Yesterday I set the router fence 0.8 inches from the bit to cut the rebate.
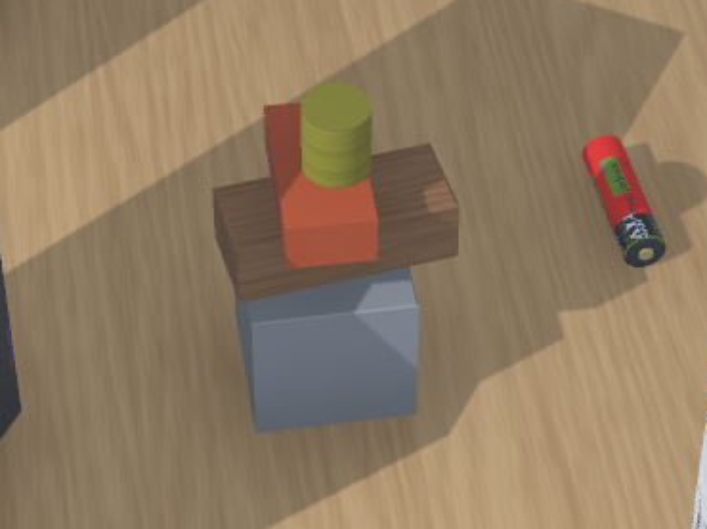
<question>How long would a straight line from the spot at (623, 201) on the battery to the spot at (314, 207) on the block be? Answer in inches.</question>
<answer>approx. 5.9 inches</answer>
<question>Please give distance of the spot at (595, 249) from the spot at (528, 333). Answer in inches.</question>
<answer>approx. 1.8 inches</answer>
